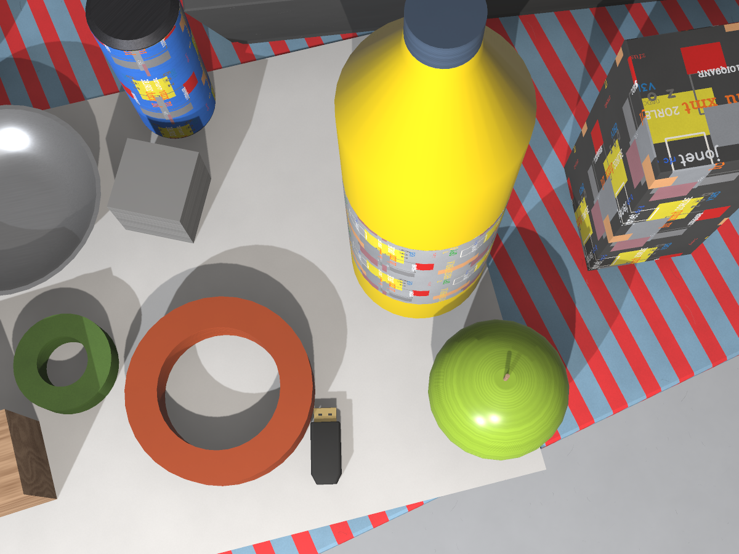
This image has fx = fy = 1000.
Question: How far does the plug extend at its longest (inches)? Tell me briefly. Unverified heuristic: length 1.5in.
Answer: Roughly 1.8in.

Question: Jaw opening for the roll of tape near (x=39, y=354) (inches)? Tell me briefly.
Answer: Probably around 2.5in.

